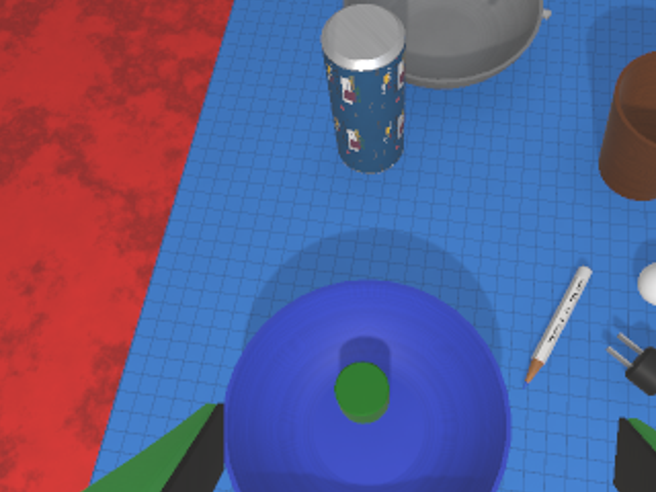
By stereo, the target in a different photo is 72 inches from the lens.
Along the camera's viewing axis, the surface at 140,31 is 55.8 inches out.
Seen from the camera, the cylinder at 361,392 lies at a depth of 16.5 inches.
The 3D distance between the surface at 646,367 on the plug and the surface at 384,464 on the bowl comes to 7.1 inches.
